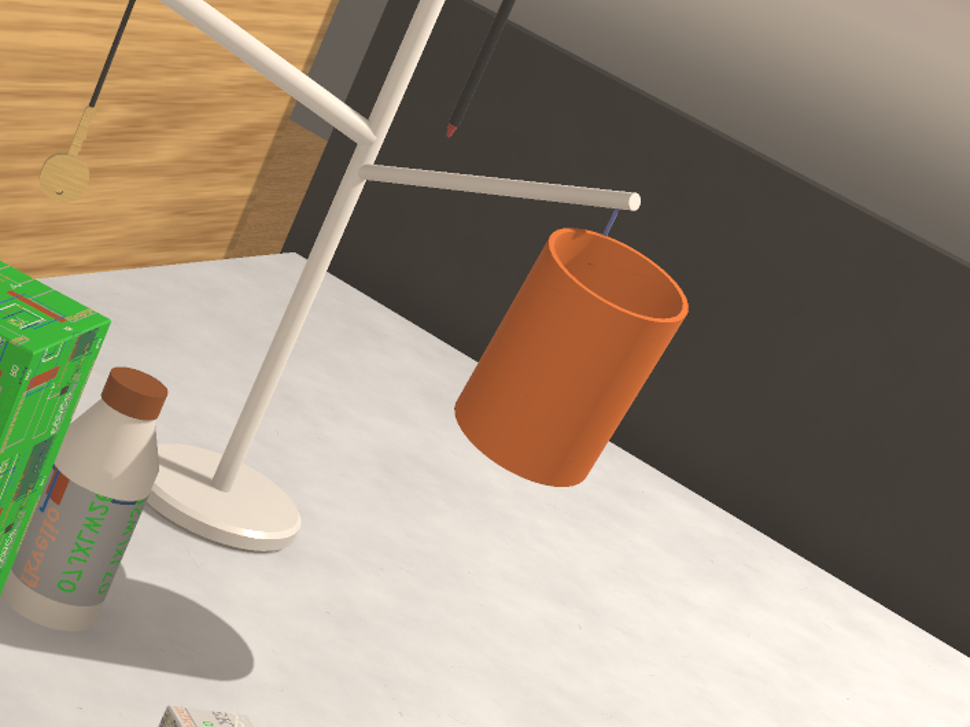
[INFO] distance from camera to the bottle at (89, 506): 43.7 inches.
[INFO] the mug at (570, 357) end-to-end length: 5 inches.
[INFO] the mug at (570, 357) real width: 2.9 inches.
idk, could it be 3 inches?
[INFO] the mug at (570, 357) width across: 2.9 inches.
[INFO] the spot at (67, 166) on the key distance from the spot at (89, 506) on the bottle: 9.1 inches.
